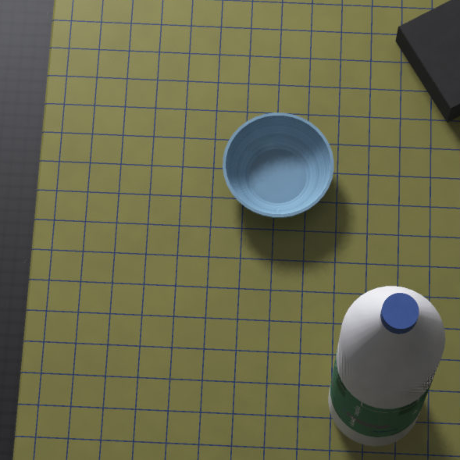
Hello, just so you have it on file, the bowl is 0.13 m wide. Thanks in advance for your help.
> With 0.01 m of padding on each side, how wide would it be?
0.15 m.
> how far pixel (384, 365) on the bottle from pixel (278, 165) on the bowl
Approx. 0.46 m.
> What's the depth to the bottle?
Approx. 1.94 m.
